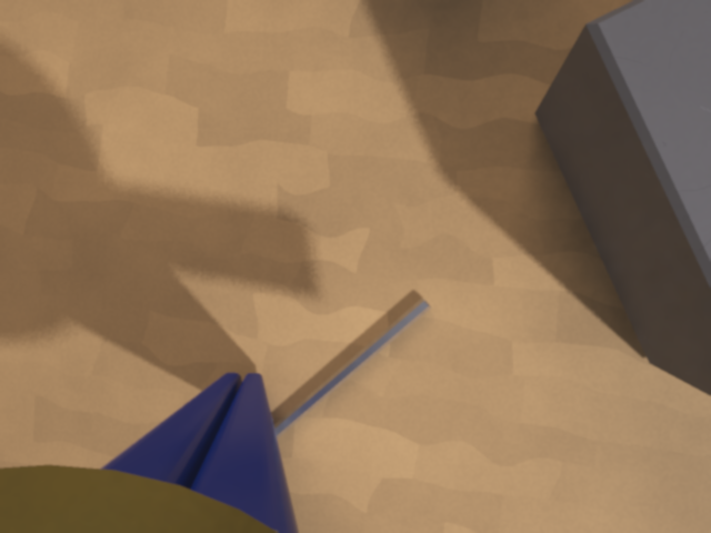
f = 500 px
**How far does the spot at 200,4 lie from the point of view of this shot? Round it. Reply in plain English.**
The distance between the lens and the spot at 200,4 is 5 inches.

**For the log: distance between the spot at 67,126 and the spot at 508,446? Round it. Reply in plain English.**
Going straight from the spot at 67,126 to the spot at 508,446 covers 5 inches.

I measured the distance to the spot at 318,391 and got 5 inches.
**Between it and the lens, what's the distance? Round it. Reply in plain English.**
The depth of the spot at 318,391 is 5 inches.

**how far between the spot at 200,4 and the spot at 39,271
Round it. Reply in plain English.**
The distance from the spot at 200,4 to the spot at 39,271 is 4 inches.

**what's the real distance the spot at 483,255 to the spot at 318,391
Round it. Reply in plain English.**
Measured in 3D, the distance from the spot at 483,255 to the spot at 318,391 is 2 inches.

